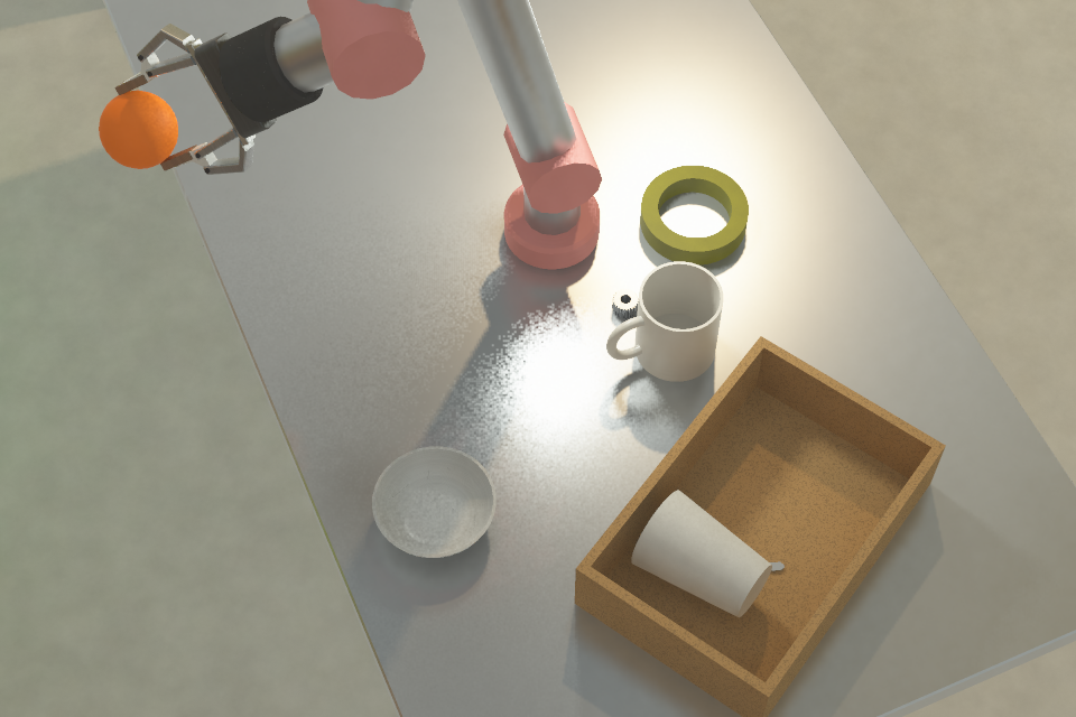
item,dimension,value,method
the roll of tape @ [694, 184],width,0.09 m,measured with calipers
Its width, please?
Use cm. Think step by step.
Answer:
True size ≈ 9.0 cm, as given
So the width is 9.0 cm.
